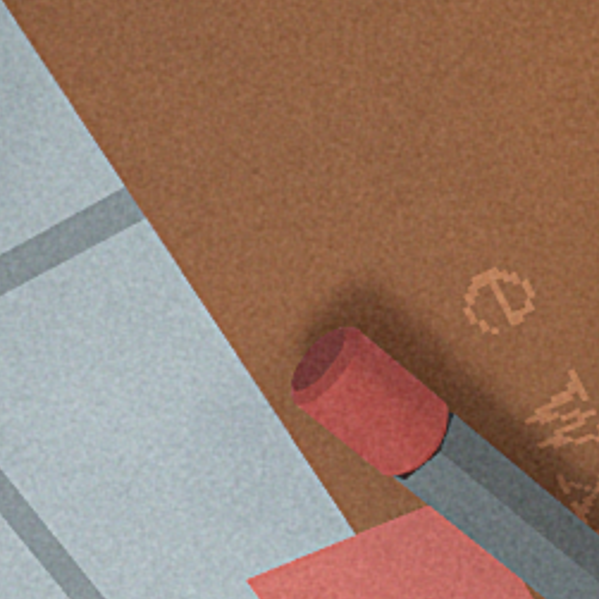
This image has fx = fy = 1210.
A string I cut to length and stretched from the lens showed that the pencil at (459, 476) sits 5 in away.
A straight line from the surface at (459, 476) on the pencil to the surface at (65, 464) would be 2 in long.
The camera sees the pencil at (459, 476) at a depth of 5 in.
